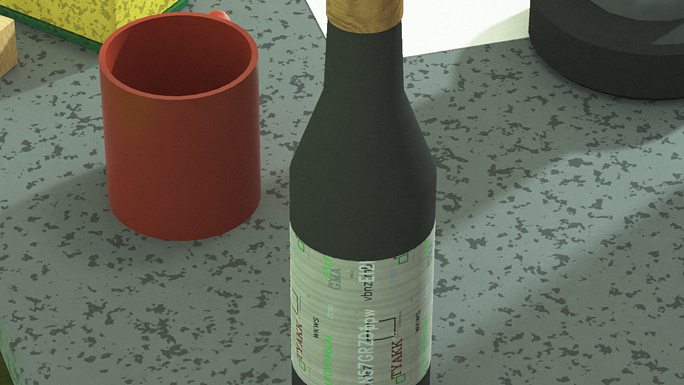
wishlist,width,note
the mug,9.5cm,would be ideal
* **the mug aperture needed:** 7.5cm
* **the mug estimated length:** 11.2cm
